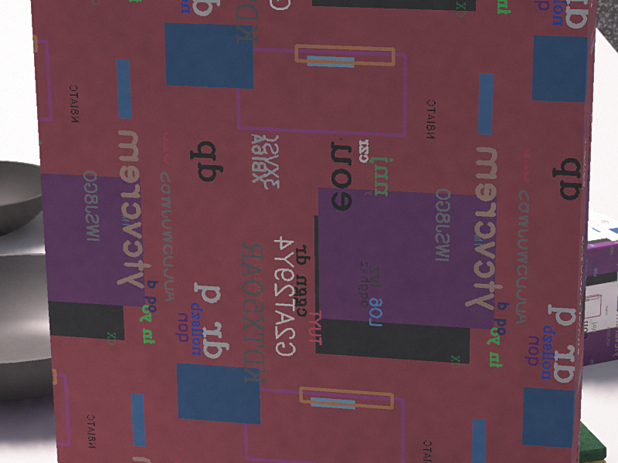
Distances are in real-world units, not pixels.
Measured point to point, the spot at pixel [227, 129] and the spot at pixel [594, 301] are 0.36 m apart.
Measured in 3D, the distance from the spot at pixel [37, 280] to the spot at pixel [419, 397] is 0.41 m.
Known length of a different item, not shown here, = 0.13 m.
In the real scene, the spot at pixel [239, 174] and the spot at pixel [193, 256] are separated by 0.04 m, point to point.
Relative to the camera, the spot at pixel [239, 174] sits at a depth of 0.76 m.
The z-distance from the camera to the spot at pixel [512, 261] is 0.74 m.
